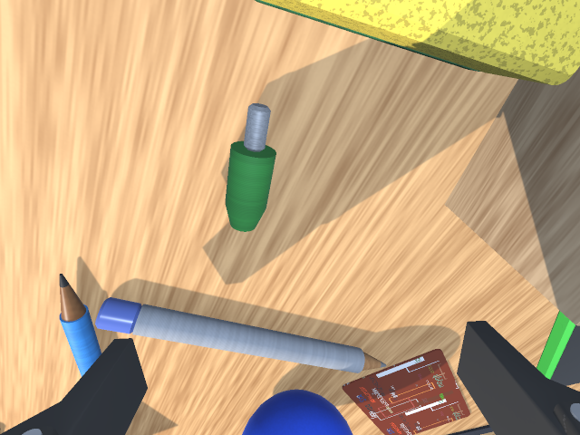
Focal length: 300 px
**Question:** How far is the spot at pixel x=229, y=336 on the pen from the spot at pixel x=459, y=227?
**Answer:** I'd say 3.6 in.

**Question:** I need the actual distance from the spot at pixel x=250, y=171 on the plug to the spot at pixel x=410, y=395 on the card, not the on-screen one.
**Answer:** approx 6.4 in

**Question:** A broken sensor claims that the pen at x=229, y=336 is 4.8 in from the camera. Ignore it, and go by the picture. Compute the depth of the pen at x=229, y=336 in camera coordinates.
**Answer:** Close to 4.4 in.

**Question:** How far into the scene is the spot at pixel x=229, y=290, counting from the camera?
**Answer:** Its depth is about 4.4 in.

